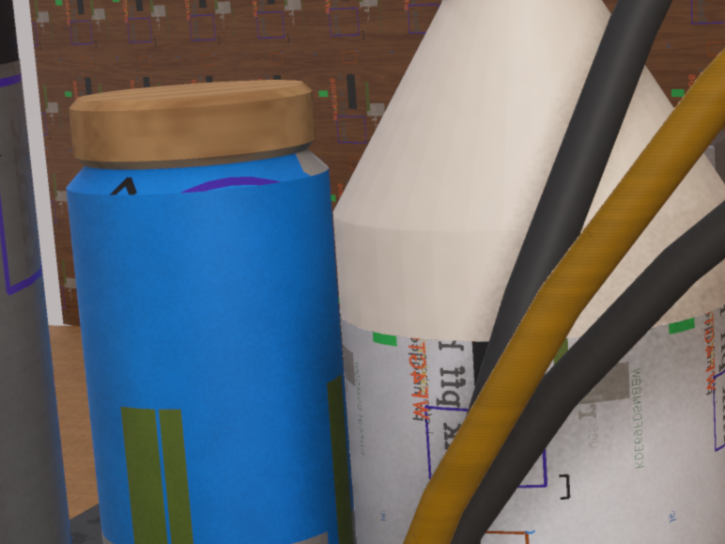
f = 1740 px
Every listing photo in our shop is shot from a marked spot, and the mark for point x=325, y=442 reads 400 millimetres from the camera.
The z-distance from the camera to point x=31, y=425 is 251 millimetres.
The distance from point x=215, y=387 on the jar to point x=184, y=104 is 62 millimetres.
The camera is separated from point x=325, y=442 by 400 millimetres.
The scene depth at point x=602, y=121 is 236 millimetres.
